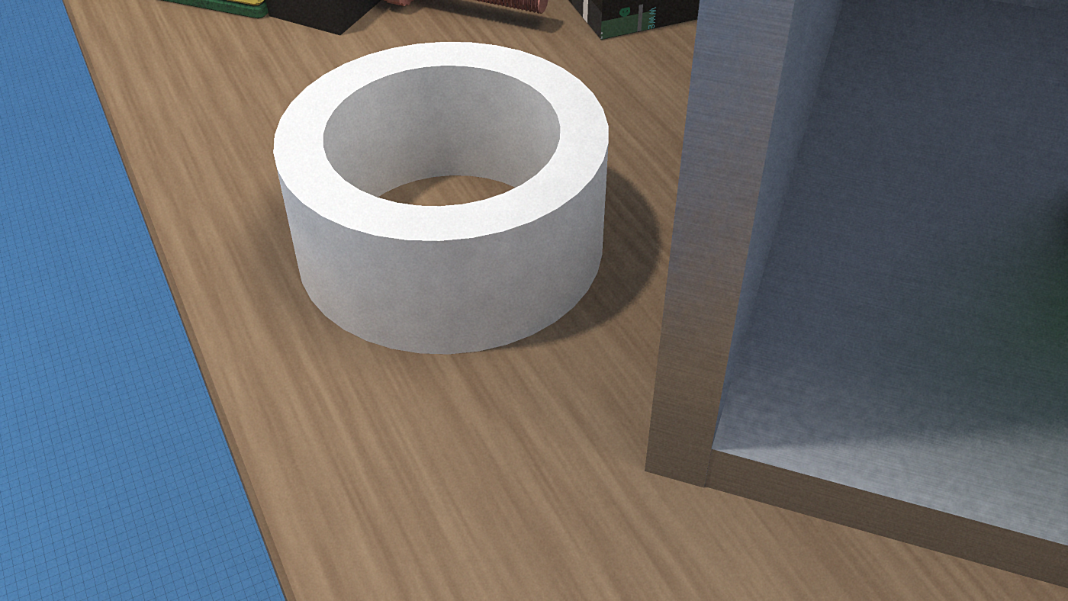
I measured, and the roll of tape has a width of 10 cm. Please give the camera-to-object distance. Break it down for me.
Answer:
Real span = 10.0 cm (from the question)
Endpoints: (283, 197), (605, 197)
Apparent span = 605 − 283 = 322 px
Focal length ≈ 1070 px
Distance = focal length × real span / apparent span = 1070 × 10.0 / 322 = 33.2 cm
